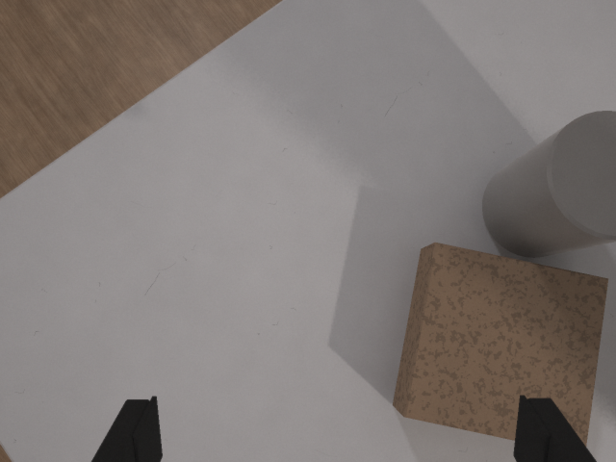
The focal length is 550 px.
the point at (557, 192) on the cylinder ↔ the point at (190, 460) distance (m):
0.214
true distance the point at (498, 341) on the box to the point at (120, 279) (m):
0.191
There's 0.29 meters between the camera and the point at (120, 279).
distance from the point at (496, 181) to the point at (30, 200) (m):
0.245
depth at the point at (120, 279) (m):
0.29
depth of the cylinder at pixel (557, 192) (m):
0.218
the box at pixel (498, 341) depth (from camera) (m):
0.257
